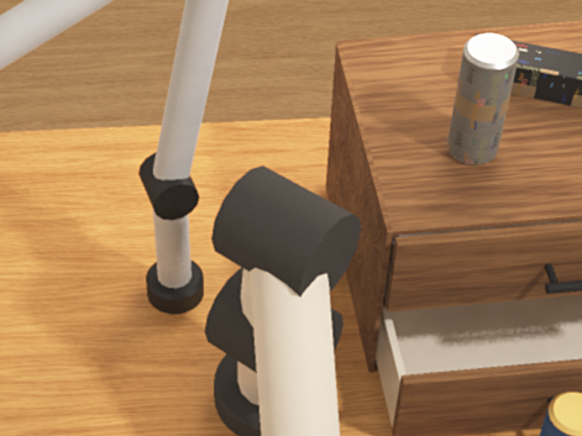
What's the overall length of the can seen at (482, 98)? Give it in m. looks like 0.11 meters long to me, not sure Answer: About 0.137 m.
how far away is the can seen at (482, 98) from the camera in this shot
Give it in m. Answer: About 1.194 m.
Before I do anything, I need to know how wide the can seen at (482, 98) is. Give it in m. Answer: About 0.05 m.
